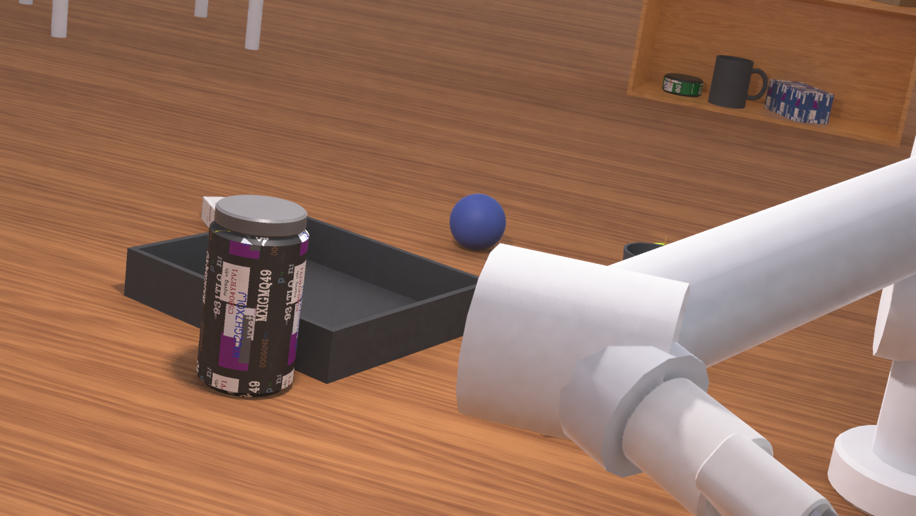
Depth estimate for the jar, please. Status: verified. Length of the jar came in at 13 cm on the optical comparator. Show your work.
True size = 13.0 cm, as given
Endpoints: (244, 396), (262, 196)
Apparent size = √((262 - 244)² + (396 - 196)²) = 201 px
Focal length ≈ 1370 px
Depth = focal length · true size / apparent size = 1370 · 13.0 / 201 = 88.6 cm
